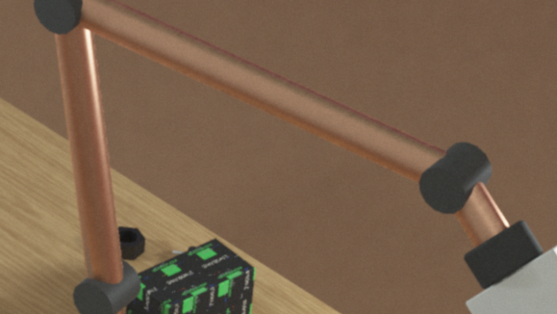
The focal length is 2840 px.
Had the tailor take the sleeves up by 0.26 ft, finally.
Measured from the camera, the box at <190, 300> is 10 ft away.
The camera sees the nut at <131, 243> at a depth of 11 ft.
